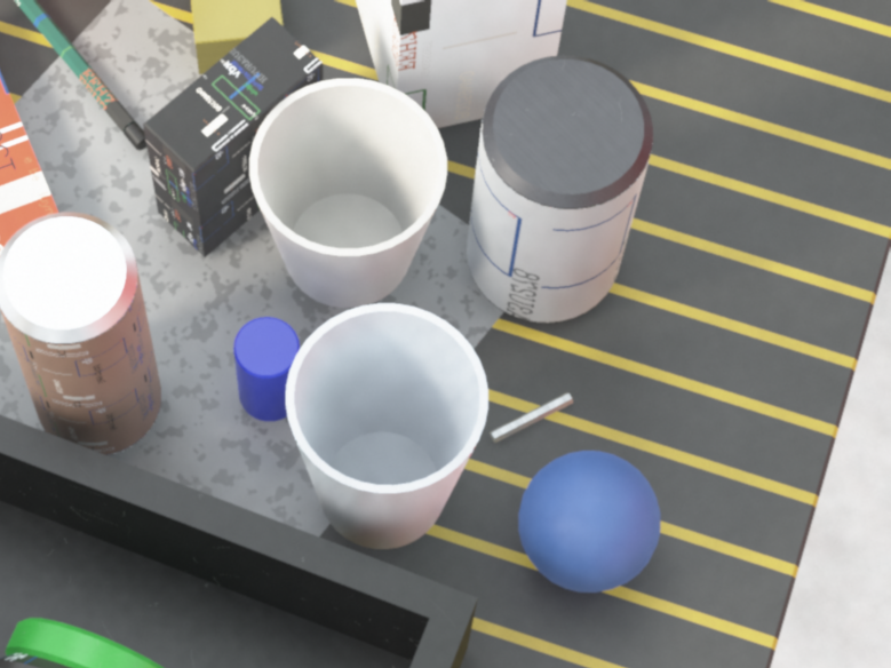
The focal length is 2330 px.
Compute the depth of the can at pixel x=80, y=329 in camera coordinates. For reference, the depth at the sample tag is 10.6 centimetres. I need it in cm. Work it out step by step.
Physical size ≈ 5.1 cm
Edge pixels: (17, 355), (146, 312)
Apparent size = √((146 - 17)² + (355 - 312)²) = 136 px
Depth = focal length × physical size / apparent size = 2330 × 5.1 / 136 = 87.4 cm
